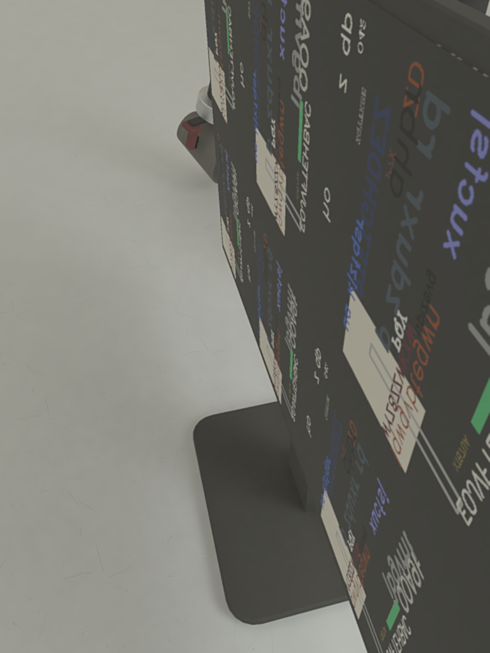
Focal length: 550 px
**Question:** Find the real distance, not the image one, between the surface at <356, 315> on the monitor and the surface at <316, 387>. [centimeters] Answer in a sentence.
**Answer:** The direct distance between the surface at <356, 315> on the monitor and the surface at <316, 387> works out to 10.9 cm.

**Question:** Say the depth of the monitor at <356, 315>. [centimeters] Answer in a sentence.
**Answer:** Measured from the camera, the monitor at <356, 315> is 25.8 cm away.

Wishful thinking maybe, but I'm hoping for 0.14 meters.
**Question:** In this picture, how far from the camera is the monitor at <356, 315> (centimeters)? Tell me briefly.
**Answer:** The scene depth at the monitor at <356, 315> is 25.8 cm.

